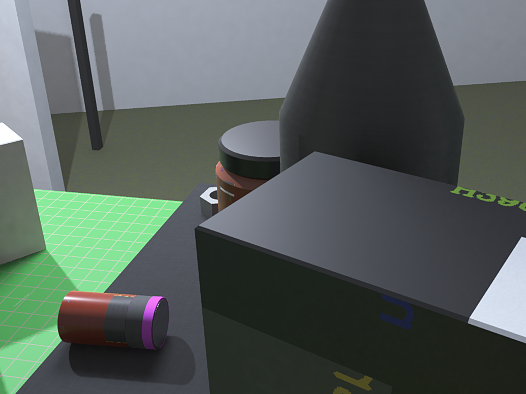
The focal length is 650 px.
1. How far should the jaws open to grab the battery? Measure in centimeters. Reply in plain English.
The span of the battery from edge to edge is 3.2 cm.
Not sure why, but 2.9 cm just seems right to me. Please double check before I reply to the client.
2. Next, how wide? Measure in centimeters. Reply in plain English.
The width of the battery is 3.2 cm.
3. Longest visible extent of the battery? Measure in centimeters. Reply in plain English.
The true length of the battery, not its pixel size, is 6.7 cm.
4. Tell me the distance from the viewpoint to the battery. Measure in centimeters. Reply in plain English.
Seen from the camera, the battery lies at a depth of 39.7 cm.
